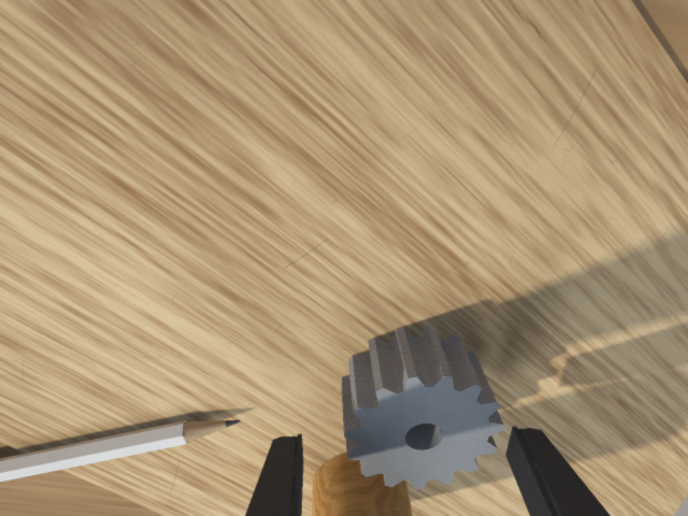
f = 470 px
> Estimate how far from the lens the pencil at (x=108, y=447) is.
Maybe 143 mm.
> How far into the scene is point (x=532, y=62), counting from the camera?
Close to 103 mm.
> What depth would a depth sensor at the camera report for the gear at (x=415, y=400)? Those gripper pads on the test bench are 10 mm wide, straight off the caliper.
It's roughly 120 mm from the lens.
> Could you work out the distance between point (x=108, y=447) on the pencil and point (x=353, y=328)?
Somewhere around 83 mm.
